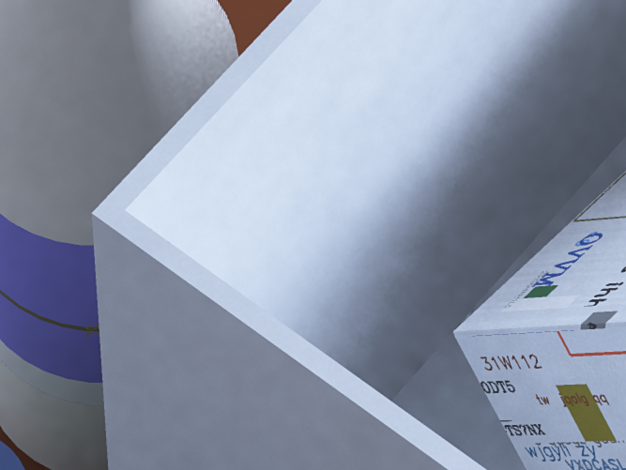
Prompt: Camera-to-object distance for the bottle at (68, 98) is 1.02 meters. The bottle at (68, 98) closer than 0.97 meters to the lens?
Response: no

